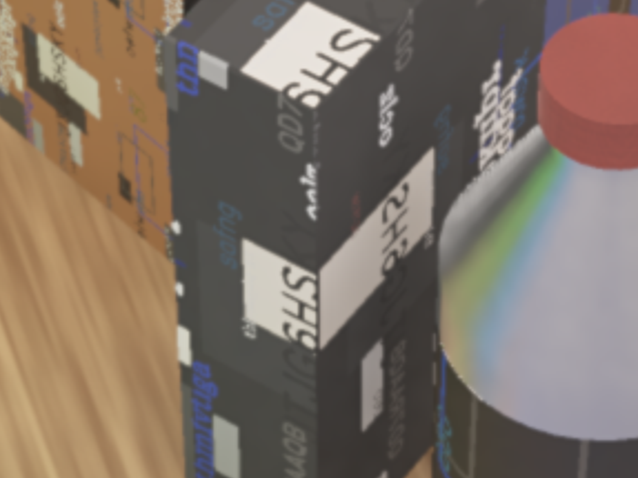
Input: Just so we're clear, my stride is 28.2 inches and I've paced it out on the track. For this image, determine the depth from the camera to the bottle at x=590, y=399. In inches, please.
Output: 28.8 inches or so.
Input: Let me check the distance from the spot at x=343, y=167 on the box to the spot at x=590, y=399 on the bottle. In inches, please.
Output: Straight line: 2.9 inches.
